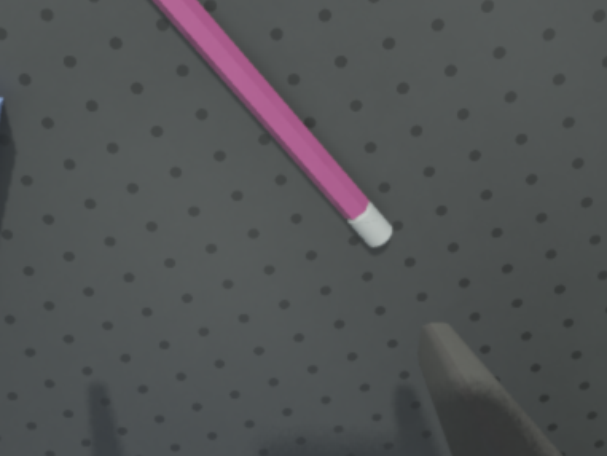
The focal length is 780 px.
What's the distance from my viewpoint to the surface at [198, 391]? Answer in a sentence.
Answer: The depth at the surface at [198, 391] is 240 millimeters.
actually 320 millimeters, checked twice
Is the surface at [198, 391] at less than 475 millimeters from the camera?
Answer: yes
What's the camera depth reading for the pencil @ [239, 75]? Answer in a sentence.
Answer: Relative to the camera, the pencil @ [239, 75] sits at a depth of 248 millimeters.
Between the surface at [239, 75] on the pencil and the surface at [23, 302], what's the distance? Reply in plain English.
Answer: Straight-line distance, the surface at [239, 75] on the pencil to the surface at [23, 302]: 124 millimeters.
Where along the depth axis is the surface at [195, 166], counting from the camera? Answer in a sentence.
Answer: The distance between the lens and the surface at [195, 166] is 272 millimeters.
